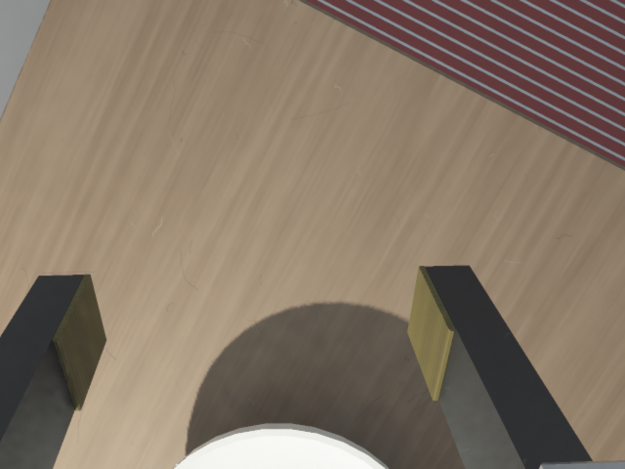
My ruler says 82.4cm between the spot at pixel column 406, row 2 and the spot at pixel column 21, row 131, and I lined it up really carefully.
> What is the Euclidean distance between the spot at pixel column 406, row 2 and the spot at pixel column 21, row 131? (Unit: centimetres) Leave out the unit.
82.4
